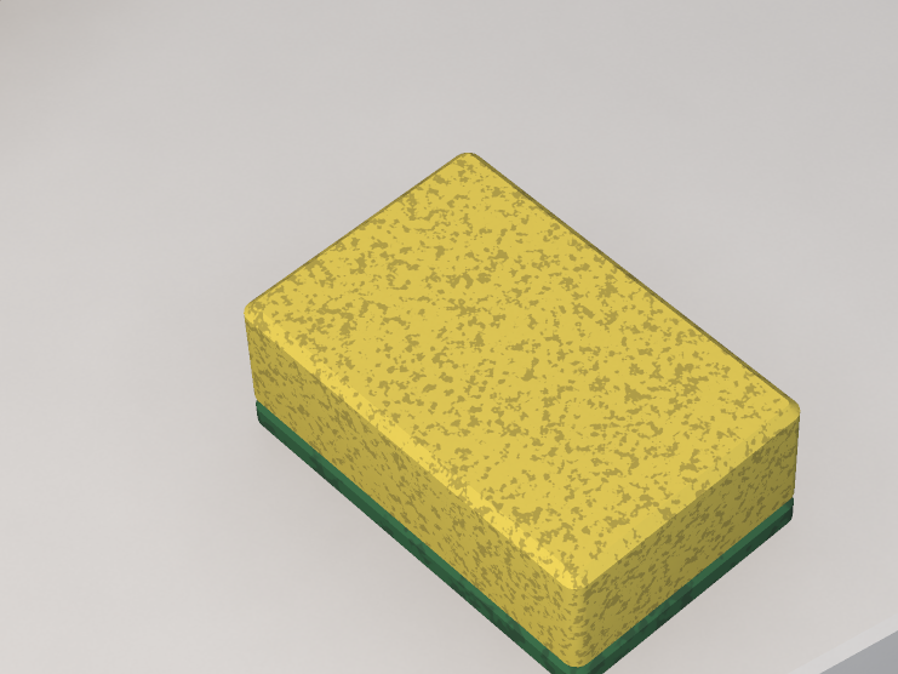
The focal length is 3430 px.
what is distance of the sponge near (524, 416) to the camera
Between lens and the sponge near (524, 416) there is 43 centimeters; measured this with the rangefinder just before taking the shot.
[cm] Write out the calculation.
Depth = 43.0 cm (given)
No estimate is needed, so the answer is 43.0 cm.
